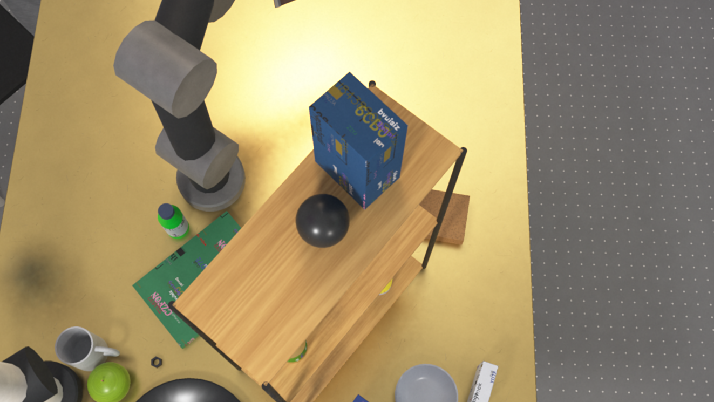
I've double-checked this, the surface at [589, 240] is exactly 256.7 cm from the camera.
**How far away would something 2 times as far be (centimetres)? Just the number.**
513.4

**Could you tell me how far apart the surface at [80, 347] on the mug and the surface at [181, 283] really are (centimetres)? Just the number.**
23.1

